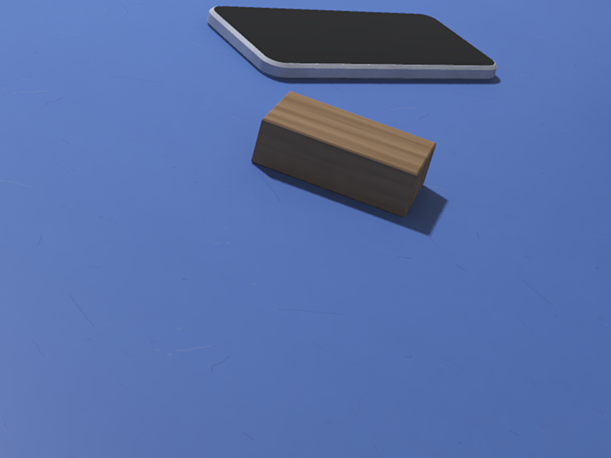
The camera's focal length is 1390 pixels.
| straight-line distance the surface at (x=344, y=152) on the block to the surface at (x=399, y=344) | 11 cm. |
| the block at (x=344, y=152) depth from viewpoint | 56 cm. |
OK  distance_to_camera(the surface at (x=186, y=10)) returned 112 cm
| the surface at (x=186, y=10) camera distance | 112 cm. |
